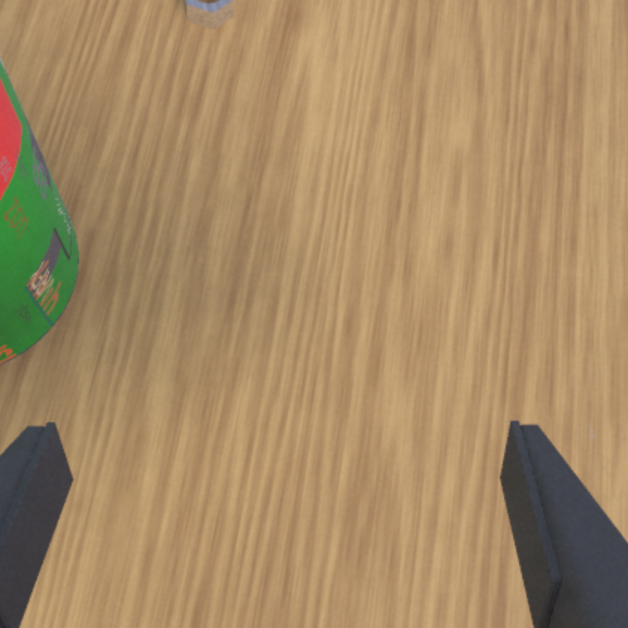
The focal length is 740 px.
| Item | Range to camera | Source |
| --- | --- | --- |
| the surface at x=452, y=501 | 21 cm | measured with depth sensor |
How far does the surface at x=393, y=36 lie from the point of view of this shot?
26 cm
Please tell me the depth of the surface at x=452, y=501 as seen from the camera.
21 cm
